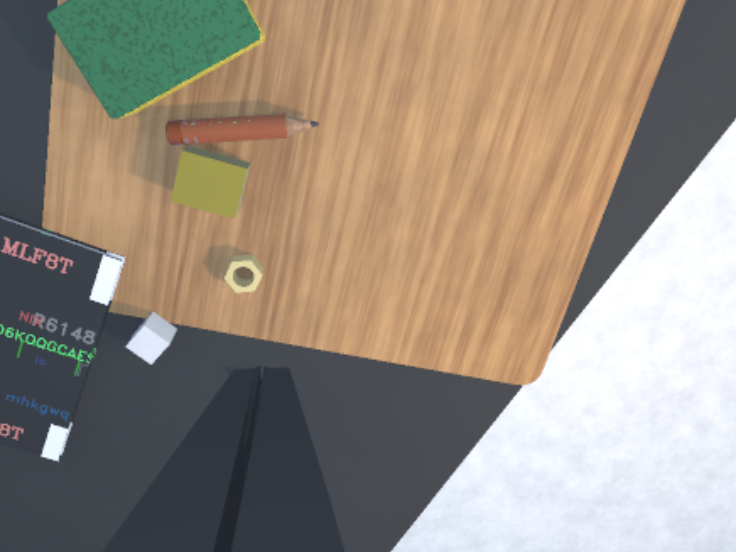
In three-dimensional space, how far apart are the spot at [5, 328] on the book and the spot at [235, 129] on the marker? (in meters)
0.245 m.
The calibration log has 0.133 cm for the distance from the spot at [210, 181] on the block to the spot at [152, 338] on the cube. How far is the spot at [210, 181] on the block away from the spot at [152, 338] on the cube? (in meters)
It looks closer to 0.133 m, so I'd double-check that 0.133 cm.
